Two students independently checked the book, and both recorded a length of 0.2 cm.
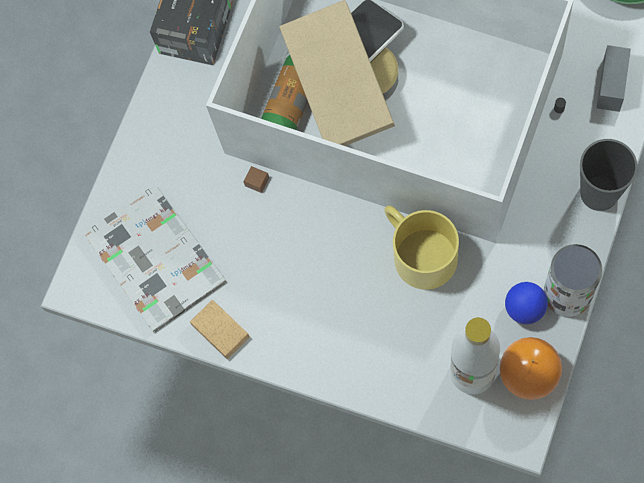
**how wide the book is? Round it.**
About 0.1m.

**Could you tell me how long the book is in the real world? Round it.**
That 0.2 cm doesn't fit this picture. I'd estimate 0.2m.

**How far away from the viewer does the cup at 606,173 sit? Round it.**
It's 1.9m away.

